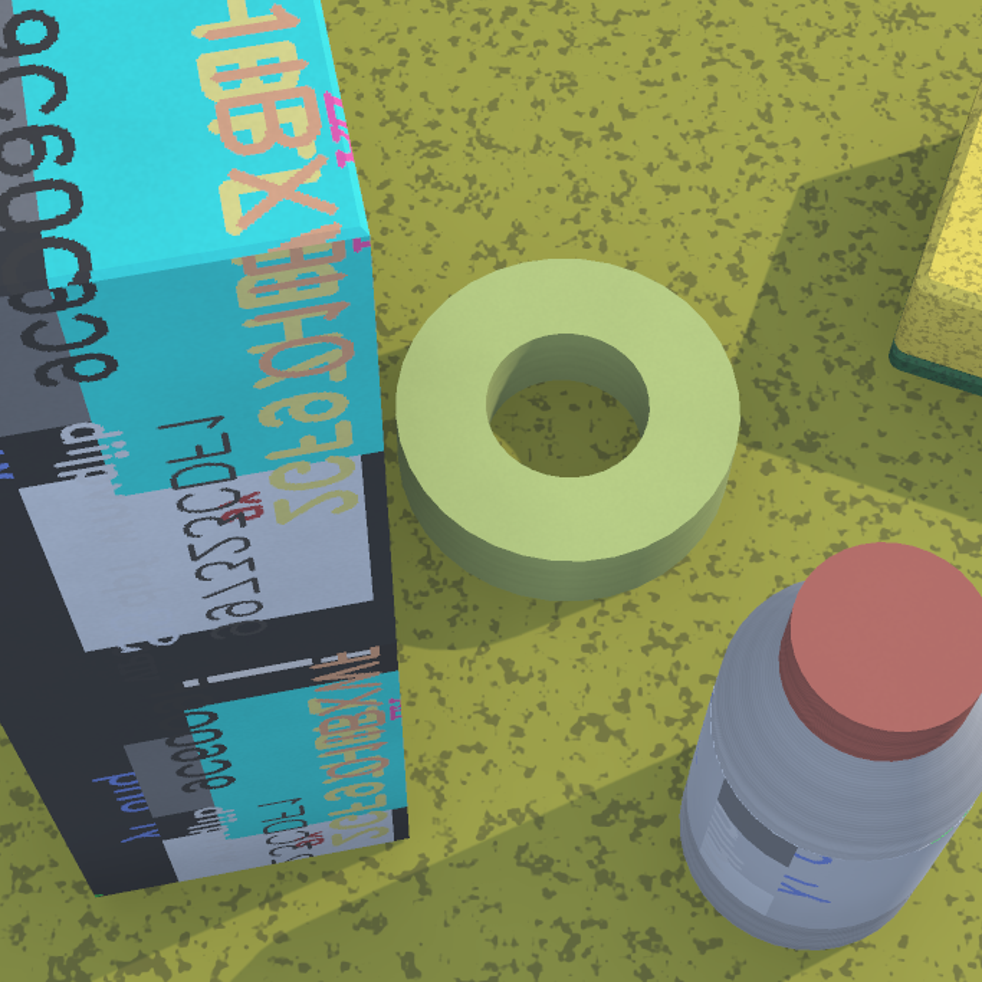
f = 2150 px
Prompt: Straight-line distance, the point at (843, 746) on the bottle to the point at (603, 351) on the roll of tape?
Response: 130 mm

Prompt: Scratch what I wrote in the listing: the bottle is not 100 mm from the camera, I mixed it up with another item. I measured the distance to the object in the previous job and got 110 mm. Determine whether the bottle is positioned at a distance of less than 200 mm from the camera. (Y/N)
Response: N

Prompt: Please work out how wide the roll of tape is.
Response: 66 mm

